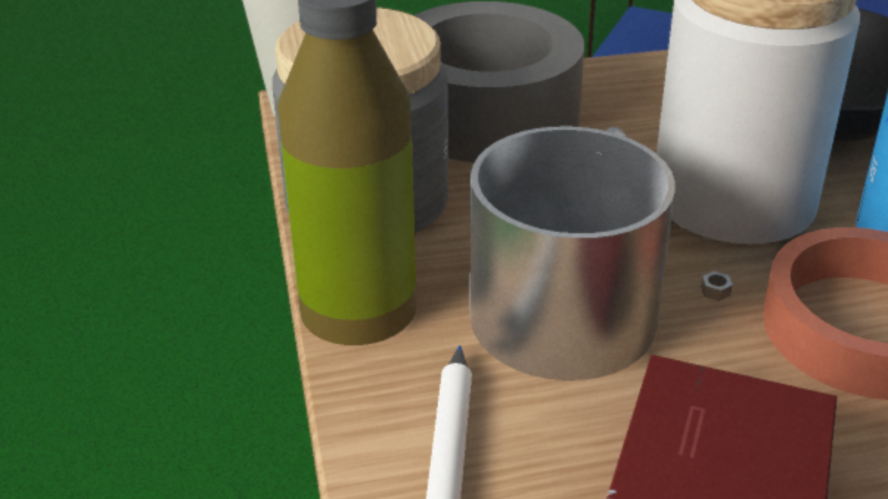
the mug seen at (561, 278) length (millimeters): 114
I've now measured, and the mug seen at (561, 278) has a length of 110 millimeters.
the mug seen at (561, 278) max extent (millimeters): 110
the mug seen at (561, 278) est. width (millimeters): 78
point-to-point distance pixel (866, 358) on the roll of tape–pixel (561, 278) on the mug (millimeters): 128
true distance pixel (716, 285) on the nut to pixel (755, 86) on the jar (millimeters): 94
